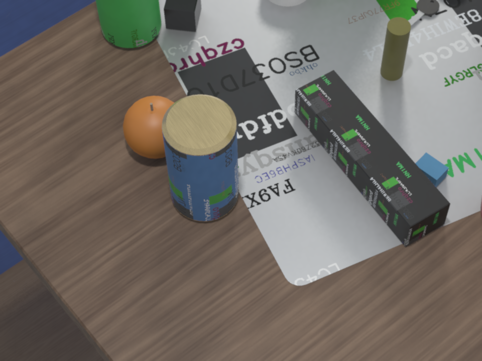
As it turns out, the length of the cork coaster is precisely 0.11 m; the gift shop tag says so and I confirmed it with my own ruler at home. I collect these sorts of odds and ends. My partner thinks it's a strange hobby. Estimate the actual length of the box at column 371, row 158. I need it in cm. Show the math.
Distance ≈ 102.3 cm
Edges: (310, 82), (432, 230)
Span in the image = √((432 - 310)² + (230 - 82)²) = 192 px
Focal length ≈ 1050 px
Actual span = distance × span in the image / focal length = 102.3 × 192 / 1050 = 18.7 cm
